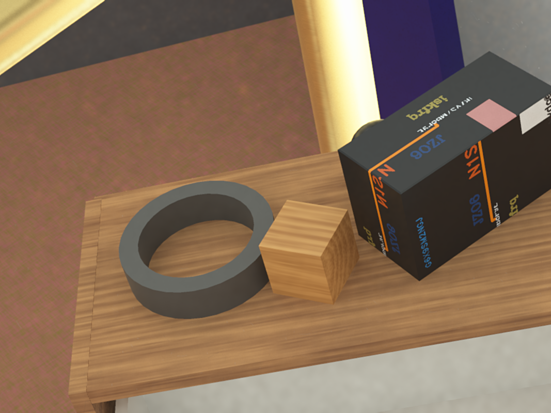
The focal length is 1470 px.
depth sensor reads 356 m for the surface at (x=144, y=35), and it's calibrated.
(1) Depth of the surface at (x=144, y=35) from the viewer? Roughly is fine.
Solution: Roughly 356 centimeters. The 356 m figure must have the wrong number or unit.
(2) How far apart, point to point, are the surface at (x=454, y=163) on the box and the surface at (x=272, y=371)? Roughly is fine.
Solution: 16 centimeters.
